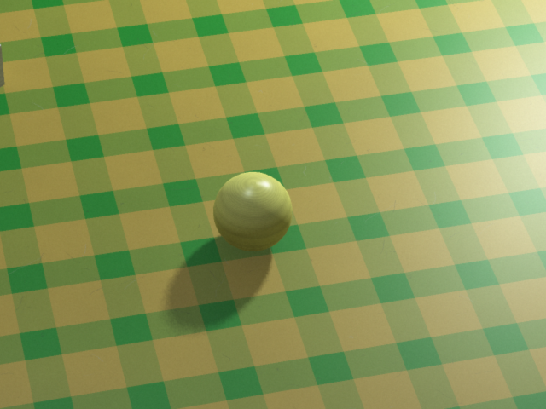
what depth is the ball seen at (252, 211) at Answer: It's about 898 millimeters away.
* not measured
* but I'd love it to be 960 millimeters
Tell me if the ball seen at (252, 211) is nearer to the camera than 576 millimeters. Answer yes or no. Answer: no
